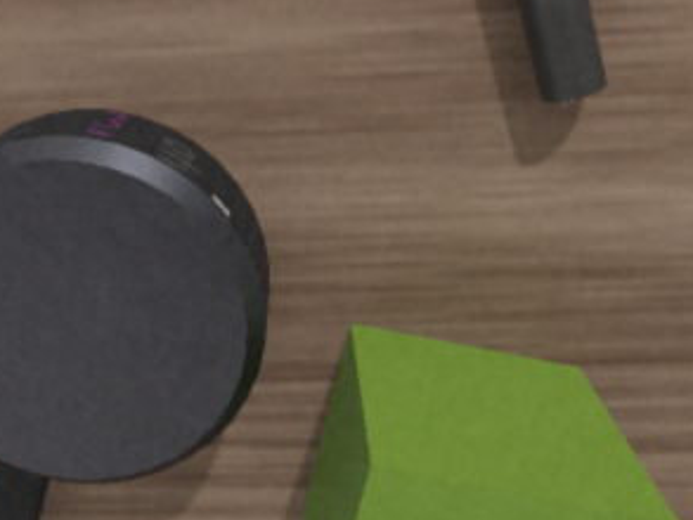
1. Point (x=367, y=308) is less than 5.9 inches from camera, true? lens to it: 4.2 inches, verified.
Yes.
